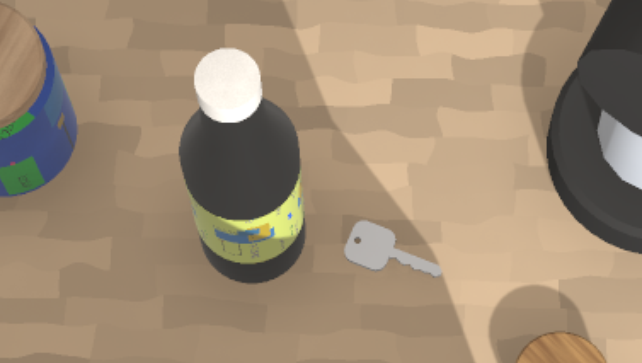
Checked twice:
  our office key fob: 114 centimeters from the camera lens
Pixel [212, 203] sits 91 centimeters from the camera.
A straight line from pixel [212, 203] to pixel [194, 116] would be 4 centimeters long.
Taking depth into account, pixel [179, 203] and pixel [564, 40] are 25 centimeters apart.
